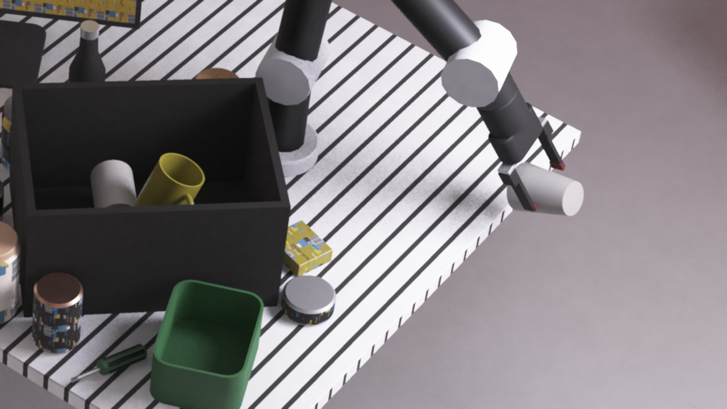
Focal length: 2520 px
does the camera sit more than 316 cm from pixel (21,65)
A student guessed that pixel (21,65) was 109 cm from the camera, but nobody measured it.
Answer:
Yes
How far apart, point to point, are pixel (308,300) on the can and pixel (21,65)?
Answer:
About 73 cm
